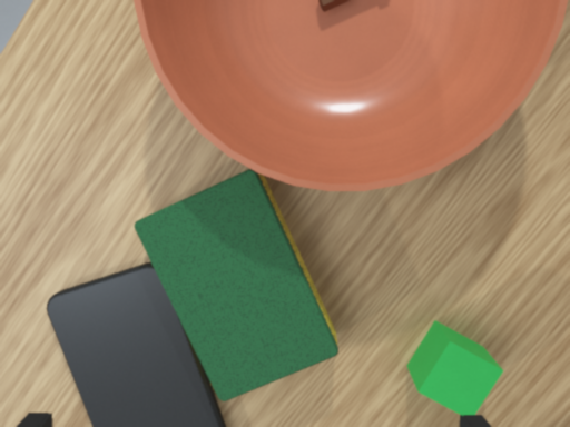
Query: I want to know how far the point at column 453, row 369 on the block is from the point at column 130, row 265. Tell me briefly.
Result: 176 millimeters
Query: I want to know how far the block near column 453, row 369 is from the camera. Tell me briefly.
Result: 245 millimeters.
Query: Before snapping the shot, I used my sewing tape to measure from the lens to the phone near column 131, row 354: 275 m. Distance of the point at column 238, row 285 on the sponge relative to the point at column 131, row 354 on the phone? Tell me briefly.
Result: Roughly 78 millimeters.
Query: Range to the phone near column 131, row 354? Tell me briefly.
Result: 275 m can't be right. It looks like about 275 millimeters.
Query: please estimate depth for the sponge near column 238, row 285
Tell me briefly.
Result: I'd say 248 millimeters.
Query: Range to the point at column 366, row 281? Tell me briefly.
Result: 272 millimeters.
